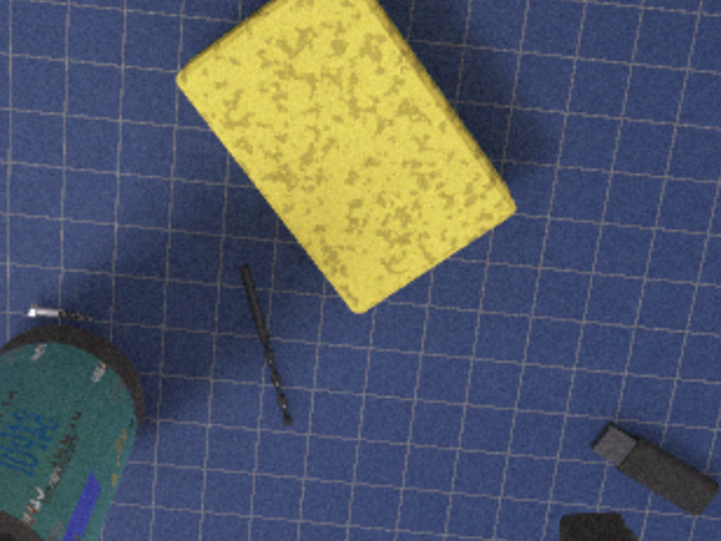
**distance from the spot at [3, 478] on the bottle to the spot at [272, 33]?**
Looks like 14.8 cm.

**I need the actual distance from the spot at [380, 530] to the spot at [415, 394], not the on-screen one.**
Somewhere around 5.9 cm.

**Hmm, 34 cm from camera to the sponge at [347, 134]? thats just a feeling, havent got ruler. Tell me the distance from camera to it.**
Roughly 33.6 cm.

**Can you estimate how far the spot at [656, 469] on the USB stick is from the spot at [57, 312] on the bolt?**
22.3 cm or so.

